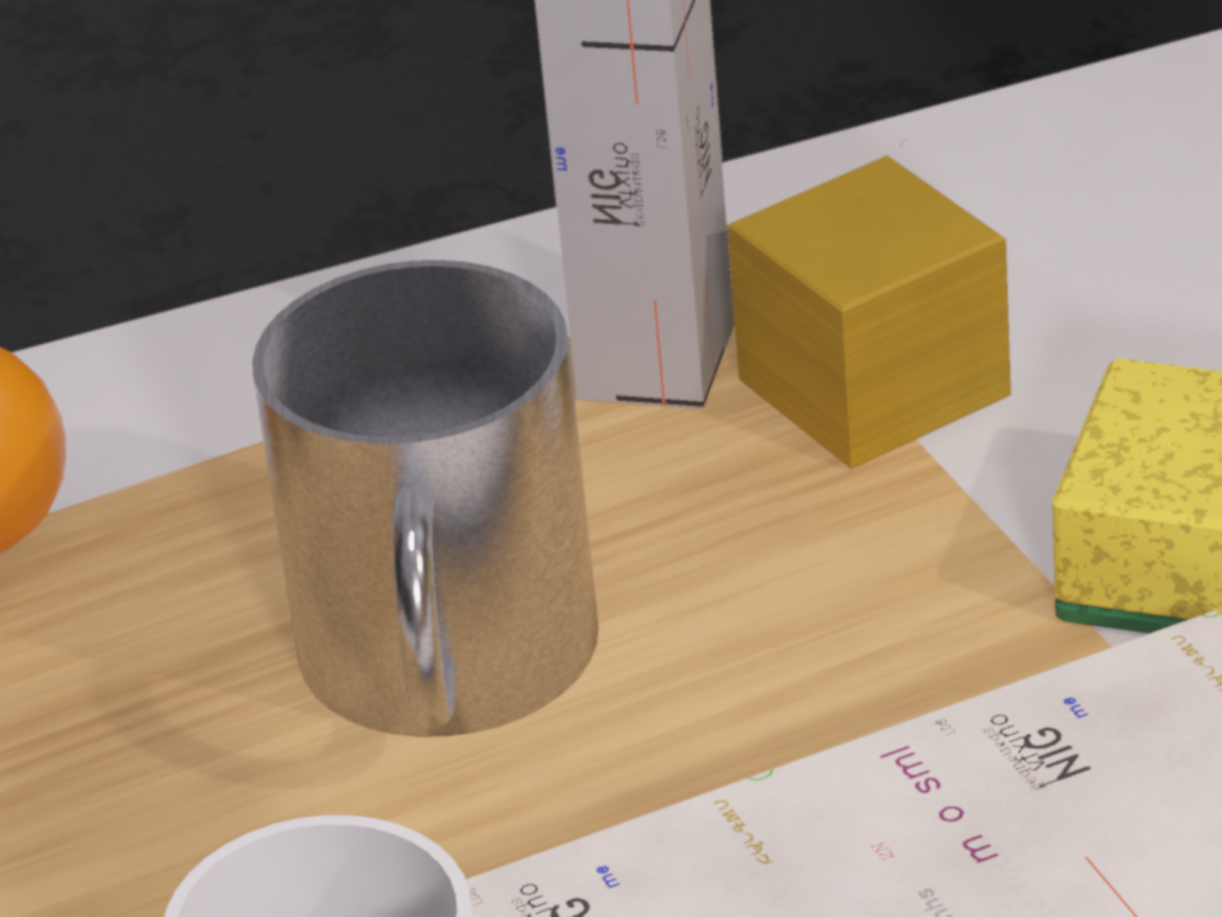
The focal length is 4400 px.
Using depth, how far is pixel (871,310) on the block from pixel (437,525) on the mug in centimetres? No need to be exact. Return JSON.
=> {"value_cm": 16}
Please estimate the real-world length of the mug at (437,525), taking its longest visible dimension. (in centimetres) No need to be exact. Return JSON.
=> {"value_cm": 13}
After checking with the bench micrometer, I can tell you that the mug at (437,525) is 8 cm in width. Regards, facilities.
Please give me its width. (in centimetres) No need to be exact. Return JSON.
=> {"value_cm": 8}
